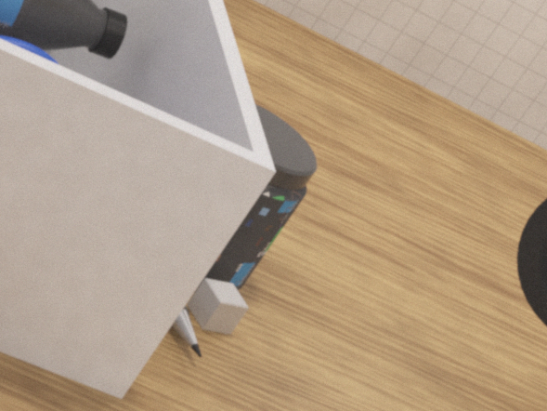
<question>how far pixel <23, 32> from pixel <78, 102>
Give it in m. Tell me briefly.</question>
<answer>Approximately 0.21 m.</answer>
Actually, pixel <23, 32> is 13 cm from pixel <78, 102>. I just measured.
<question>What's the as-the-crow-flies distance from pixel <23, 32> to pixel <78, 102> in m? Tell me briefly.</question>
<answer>Straight line: 0.13 m.</answer>
